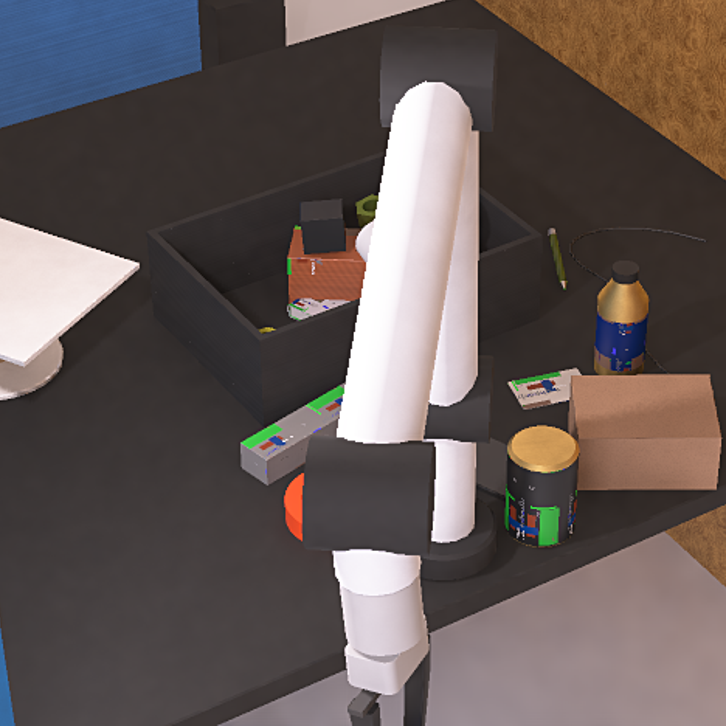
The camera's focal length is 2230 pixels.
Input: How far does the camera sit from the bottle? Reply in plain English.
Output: 2.52 m from the camera.
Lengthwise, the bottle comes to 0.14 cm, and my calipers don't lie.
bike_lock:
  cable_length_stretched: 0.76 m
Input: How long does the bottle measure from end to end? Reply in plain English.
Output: About 0.14 m, going by the photo. Is 0.14 cm a typo?
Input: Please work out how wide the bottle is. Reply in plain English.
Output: 0.05 m wide.
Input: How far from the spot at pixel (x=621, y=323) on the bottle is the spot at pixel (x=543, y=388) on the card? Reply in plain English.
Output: roughly 0.12 m
